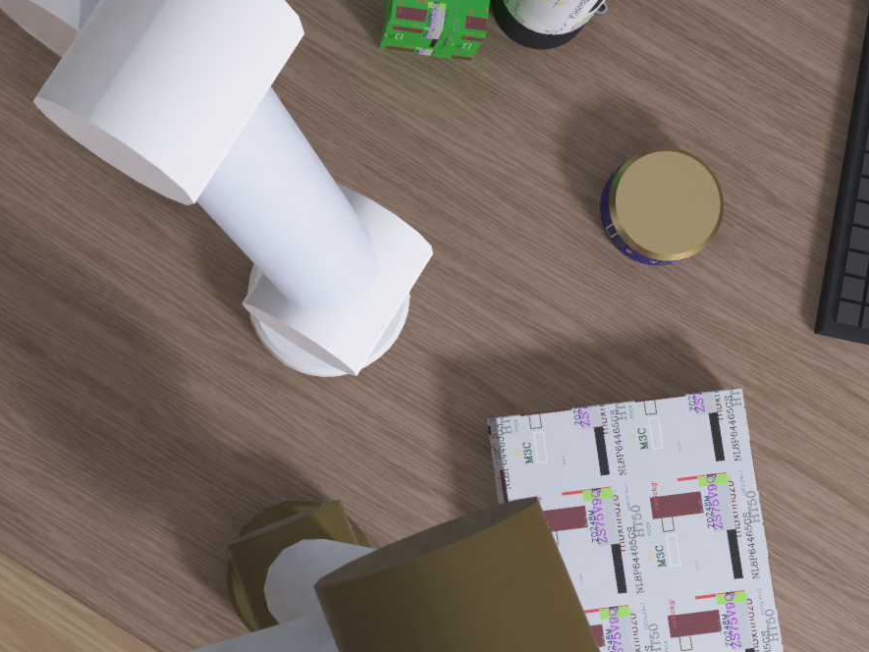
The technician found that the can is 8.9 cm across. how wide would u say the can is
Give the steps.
Real size ≈ 8.9 cm, as given
There's nothing to calculate: the width is 8.9 cm.
